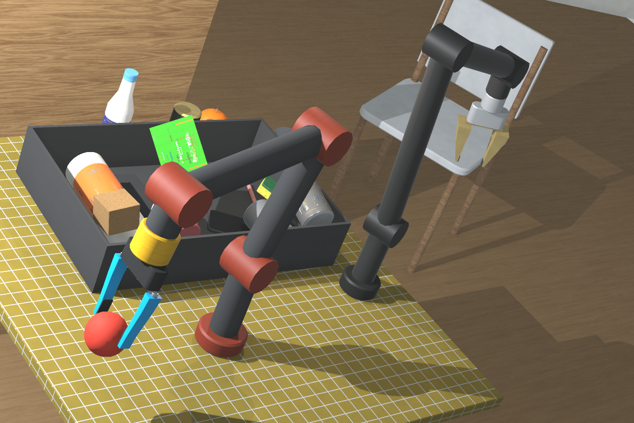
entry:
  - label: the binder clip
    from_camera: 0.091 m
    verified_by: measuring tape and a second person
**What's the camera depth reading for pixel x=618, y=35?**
That's 7.41 m.

